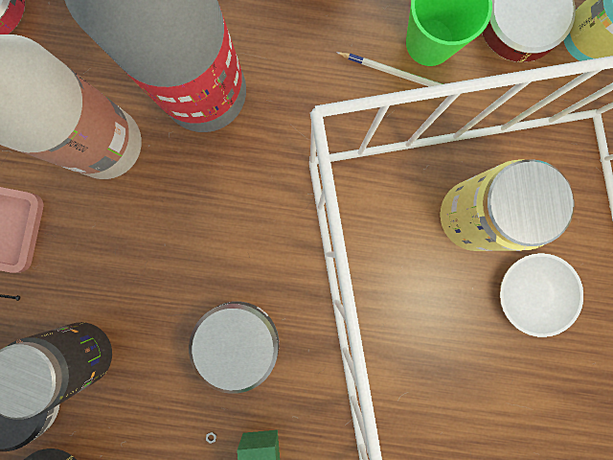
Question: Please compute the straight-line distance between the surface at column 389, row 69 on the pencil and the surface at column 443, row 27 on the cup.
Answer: Around 7.2 cm.

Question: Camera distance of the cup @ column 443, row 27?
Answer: Around 56.9 cm.

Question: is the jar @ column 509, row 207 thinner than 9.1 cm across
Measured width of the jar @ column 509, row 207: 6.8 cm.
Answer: Yes

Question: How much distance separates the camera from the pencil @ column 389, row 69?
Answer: The depth is 56.2 cm.

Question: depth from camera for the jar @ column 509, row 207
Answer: That's 41.8 cm.

